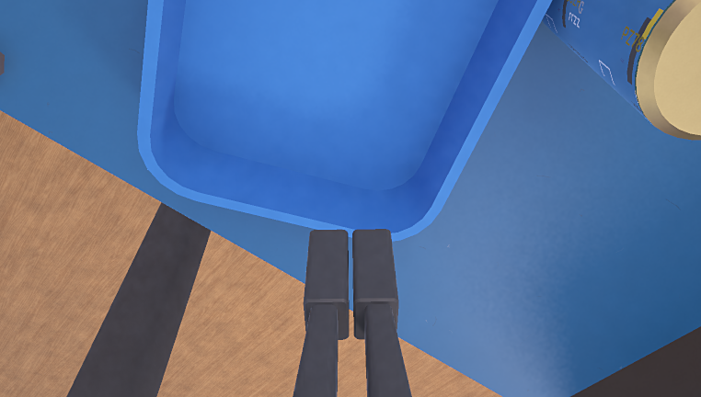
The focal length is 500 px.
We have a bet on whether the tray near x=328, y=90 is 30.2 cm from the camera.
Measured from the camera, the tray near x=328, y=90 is 29.7 cm away.
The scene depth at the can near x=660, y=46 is 16.4 cm.
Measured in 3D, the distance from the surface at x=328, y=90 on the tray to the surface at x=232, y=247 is 134.9 cm.
